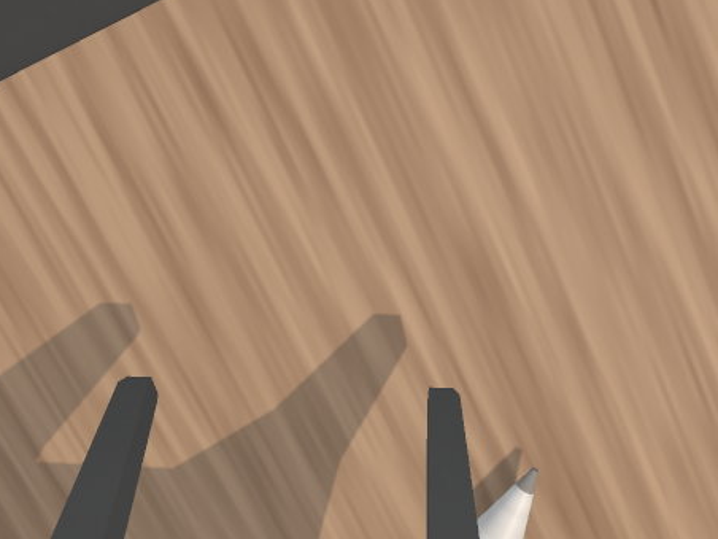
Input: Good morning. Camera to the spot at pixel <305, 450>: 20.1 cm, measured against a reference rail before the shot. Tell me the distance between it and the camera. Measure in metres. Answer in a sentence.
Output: Along the camera's viewing axis, the spot at pixel <305, 450> is 0.201 m out.
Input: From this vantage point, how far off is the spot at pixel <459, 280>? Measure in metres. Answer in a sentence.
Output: The camera is separated from the spot at pixel <459, 280> by 0.186 m.
